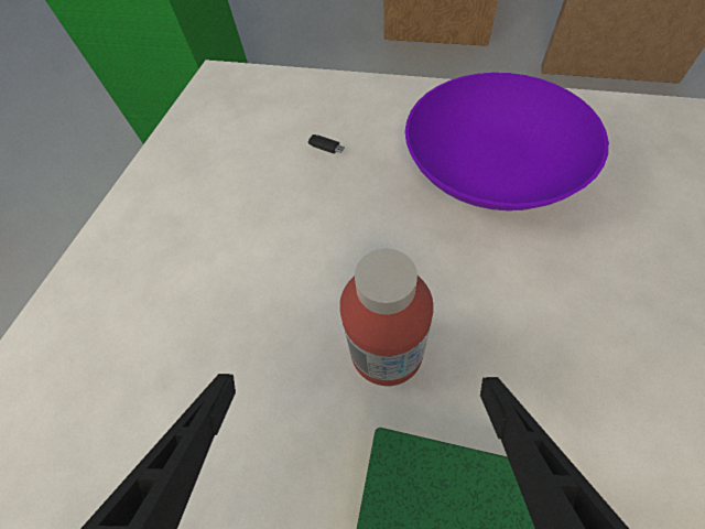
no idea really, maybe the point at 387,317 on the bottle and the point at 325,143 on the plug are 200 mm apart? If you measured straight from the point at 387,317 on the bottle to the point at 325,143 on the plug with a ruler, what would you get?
241 mm
